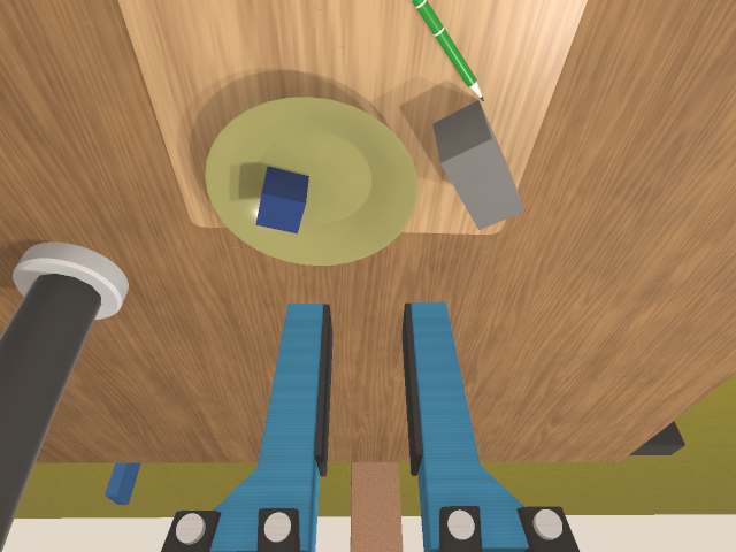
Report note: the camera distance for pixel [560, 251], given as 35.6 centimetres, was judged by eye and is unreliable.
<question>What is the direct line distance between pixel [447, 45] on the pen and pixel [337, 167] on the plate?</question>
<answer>11.2 centimetres</answer>
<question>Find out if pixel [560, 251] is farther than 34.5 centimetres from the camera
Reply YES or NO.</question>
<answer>YES</answer>
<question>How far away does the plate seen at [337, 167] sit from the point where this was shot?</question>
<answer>33.8 centimetres</answer>
